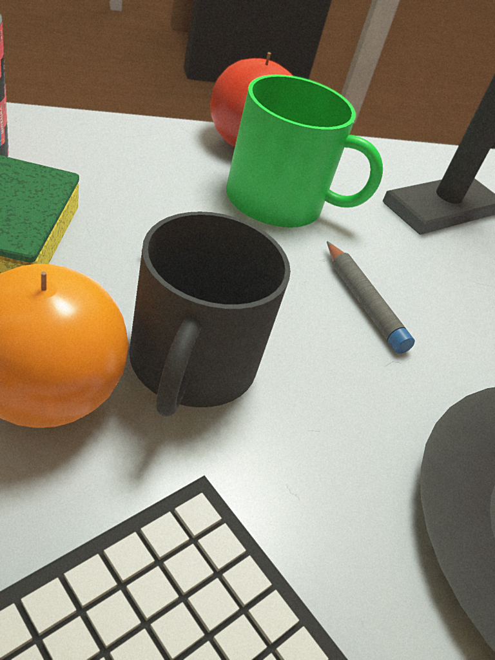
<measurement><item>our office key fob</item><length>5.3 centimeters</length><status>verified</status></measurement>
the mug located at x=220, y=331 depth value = 32.1 centimeters.
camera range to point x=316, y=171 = 48.2 centimeters.
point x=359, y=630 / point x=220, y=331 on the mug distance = 15.7 centimeters.
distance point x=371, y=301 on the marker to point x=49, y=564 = 27.7 centimeters.
